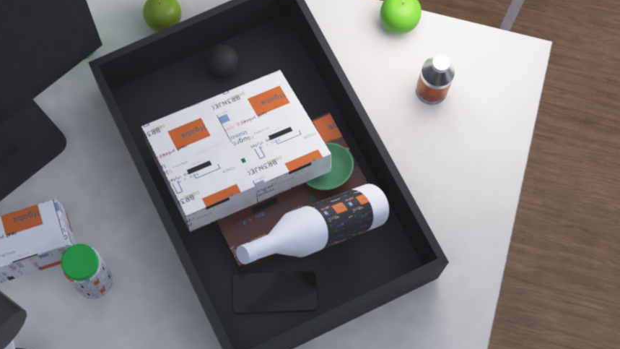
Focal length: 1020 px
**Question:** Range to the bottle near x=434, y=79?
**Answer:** 182cm

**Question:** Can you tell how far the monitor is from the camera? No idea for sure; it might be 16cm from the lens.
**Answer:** 172cm

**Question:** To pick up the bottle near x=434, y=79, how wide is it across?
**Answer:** 6cm

